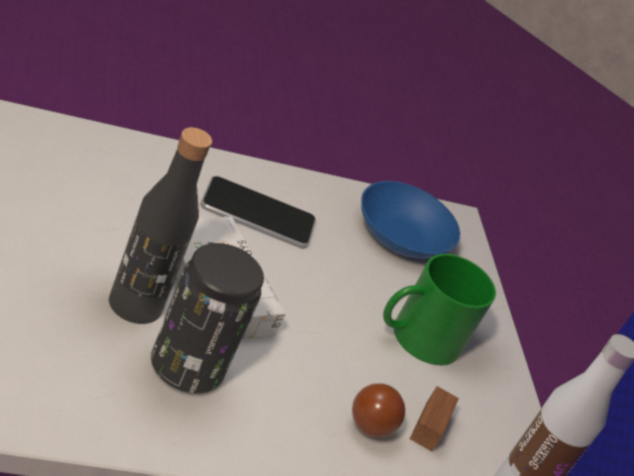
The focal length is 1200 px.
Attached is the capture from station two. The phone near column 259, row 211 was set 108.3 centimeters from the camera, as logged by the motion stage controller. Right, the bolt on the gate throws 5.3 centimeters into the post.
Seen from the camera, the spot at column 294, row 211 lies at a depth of 110.2 centimeters.
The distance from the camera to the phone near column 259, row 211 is 108.3 centimeters.
